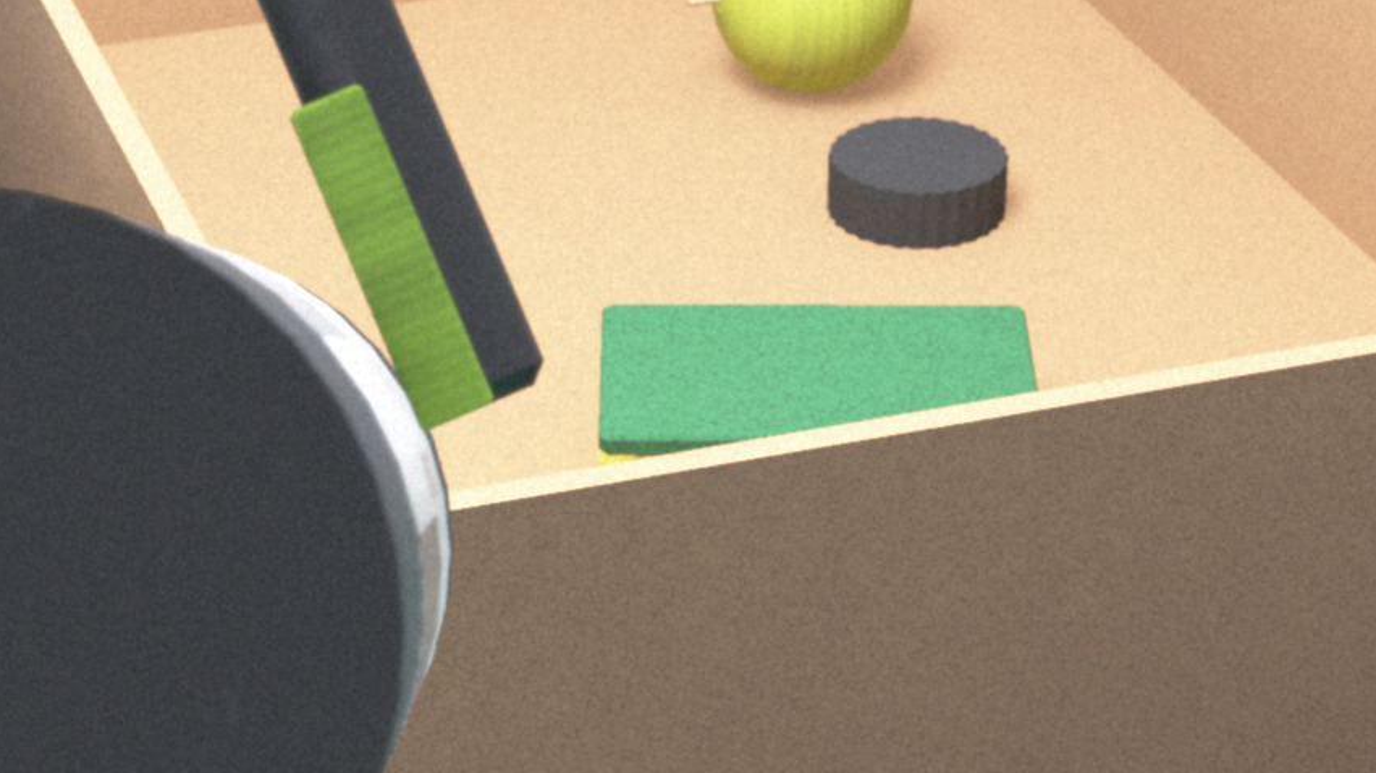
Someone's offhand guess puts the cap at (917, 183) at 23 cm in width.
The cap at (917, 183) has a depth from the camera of 117.7 cm.
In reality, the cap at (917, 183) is 5.2 cm wide.
